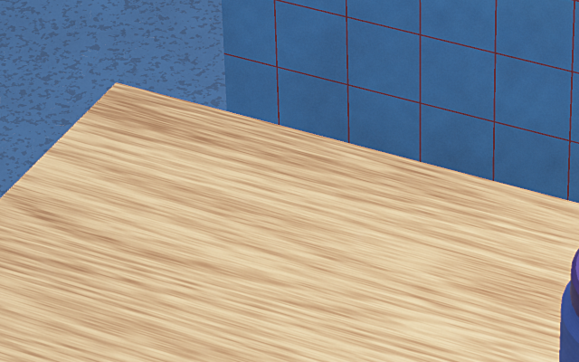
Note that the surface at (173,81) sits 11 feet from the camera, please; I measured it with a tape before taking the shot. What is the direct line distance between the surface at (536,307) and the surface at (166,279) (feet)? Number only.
0.7
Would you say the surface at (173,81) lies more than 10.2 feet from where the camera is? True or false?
true
